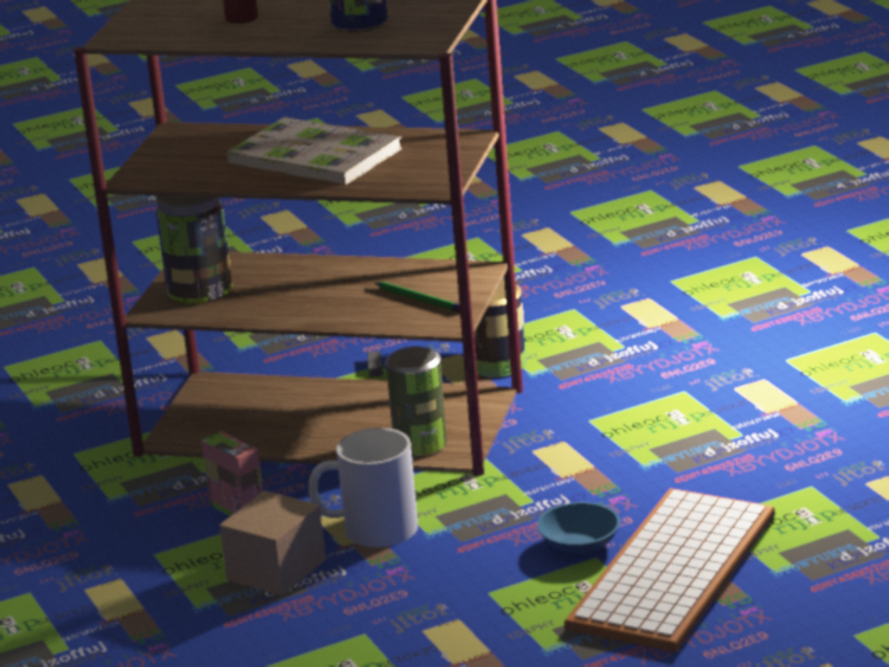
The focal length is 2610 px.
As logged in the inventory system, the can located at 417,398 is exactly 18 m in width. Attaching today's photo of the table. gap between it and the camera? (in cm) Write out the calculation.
18 m can't be right, so I'll go by the picture.
Real size ≈ 6.4 cm
Edges: (389, 404), (441, 399)
Size in the image = sqrt((441 - 389)^2 + (404 - 399)^2) = 52 px
Depth = focal length * real size / size in the image = 2610 * 6.4 / 52 = 321.2 cm
